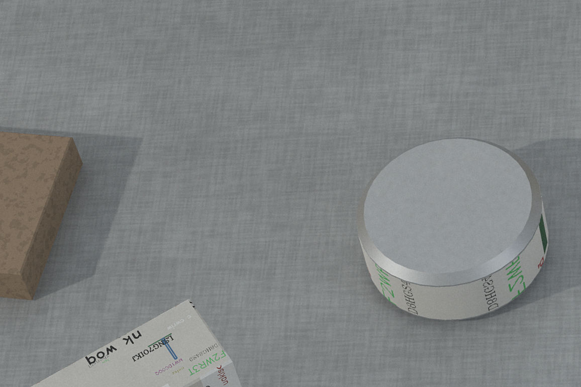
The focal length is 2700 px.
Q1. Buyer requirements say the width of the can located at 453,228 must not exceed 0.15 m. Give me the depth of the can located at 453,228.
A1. The can located at 453,228 sits about 1.21 m away.

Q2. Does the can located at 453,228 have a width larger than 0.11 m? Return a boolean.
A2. false

